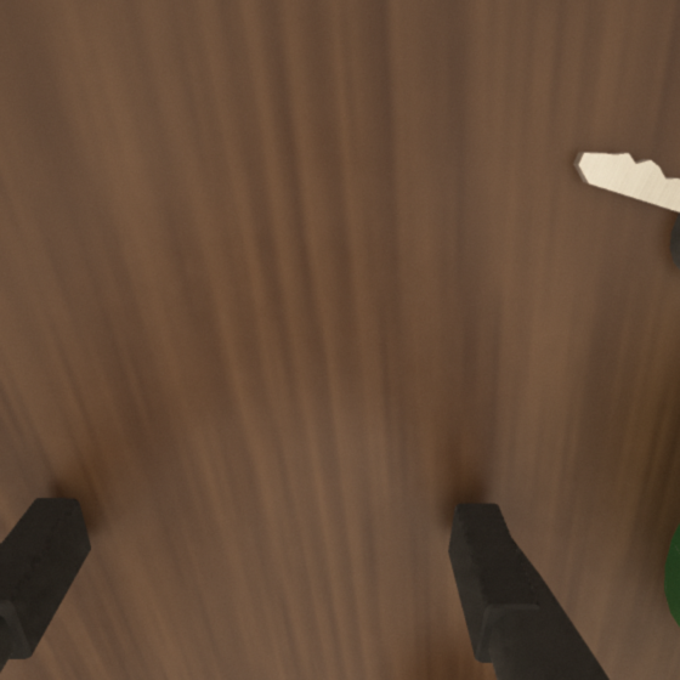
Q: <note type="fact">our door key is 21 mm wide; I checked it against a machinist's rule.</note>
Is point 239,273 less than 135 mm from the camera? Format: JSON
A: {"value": true}
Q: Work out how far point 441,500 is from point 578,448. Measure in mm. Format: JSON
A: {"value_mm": 32}
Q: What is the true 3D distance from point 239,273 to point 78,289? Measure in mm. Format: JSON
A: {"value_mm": 30}
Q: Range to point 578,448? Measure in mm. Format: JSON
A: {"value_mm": 108}
